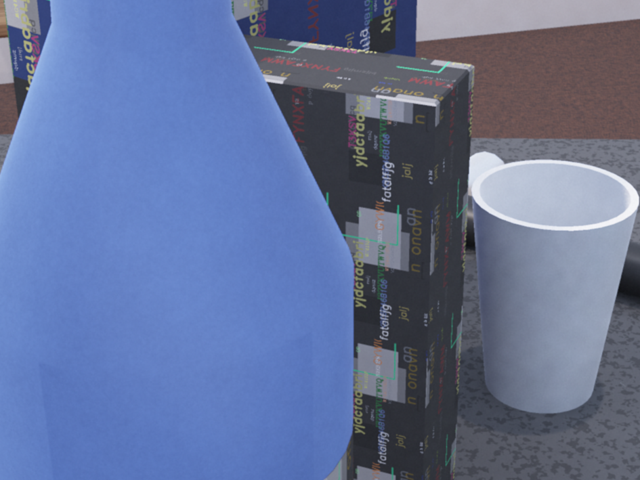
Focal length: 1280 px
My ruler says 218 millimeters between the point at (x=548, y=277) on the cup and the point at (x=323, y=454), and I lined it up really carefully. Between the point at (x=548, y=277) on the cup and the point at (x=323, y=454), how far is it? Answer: 218 millimeters
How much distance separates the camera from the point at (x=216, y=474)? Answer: approximately 194 millimeters
